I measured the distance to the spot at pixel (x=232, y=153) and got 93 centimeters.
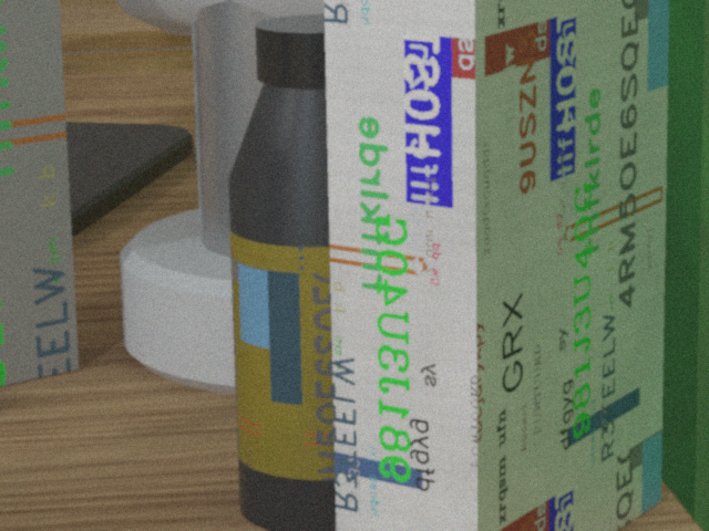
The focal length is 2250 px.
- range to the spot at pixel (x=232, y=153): 93 centimeters
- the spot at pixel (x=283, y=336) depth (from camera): 75 centimeters
